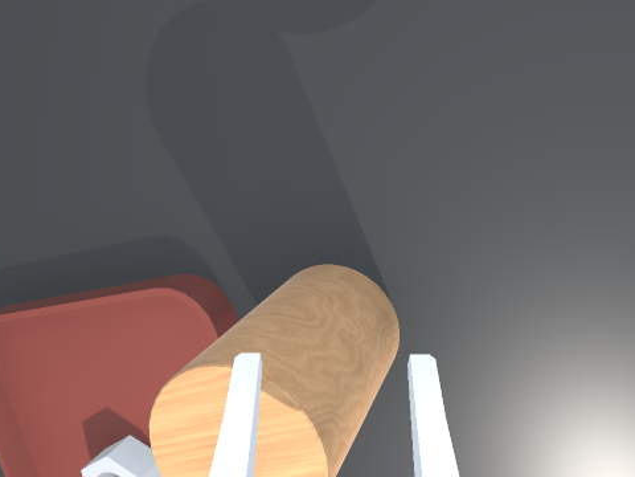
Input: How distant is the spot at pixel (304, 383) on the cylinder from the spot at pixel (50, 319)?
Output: 174 mm.
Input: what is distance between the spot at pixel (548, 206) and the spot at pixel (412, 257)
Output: 50 mm.
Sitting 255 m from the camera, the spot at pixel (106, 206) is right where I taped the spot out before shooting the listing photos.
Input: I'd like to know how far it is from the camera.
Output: It looks closer to 255 mm, so I'd double-check that 255 m.
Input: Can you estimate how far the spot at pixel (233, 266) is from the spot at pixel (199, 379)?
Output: 92 mm.
